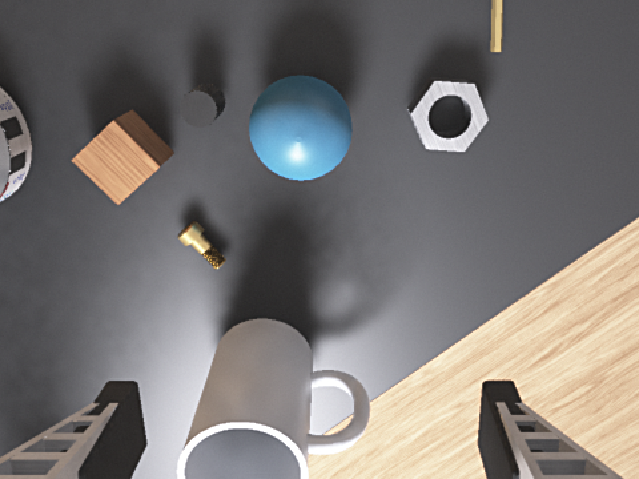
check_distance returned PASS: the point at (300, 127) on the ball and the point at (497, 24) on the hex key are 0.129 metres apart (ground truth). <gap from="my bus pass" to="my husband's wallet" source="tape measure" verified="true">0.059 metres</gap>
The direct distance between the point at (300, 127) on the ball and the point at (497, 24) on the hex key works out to 0.129 metres.
